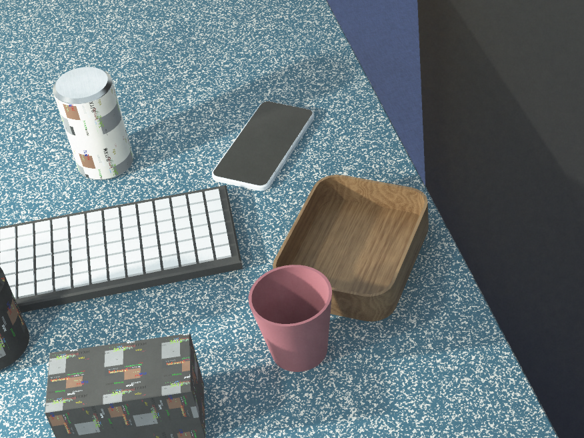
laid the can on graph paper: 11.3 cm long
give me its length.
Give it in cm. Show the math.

Actual size = 11.3 cm (given)
So the length is 11.3 cm.
